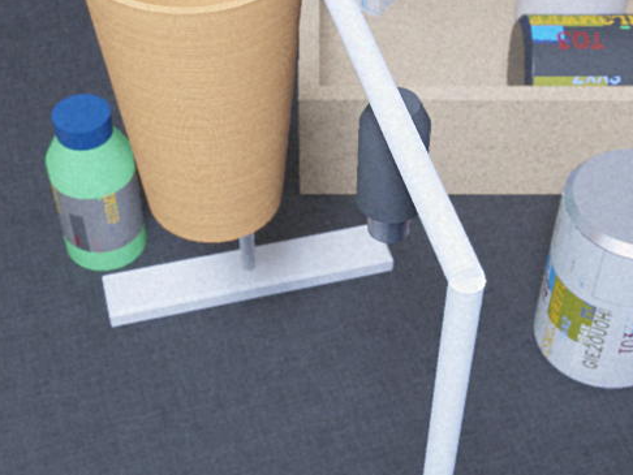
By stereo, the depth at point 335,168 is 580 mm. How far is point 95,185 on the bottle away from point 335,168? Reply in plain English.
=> I get 124 mm.
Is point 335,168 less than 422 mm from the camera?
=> No
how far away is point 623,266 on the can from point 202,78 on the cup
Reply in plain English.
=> It comes to 218 mm.
